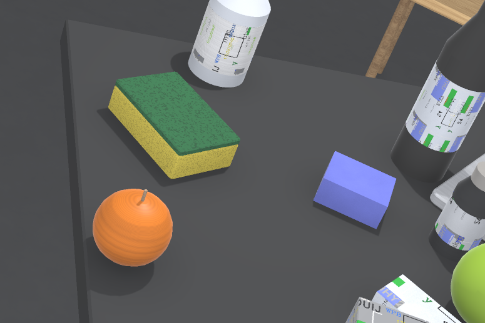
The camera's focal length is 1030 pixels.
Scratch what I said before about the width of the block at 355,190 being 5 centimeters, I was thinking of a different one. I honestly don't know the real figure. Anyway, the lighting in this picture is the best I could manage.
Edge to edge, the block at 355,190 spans 6.5 centimeters.
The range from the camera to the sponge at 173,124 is 90.9 centimeters.
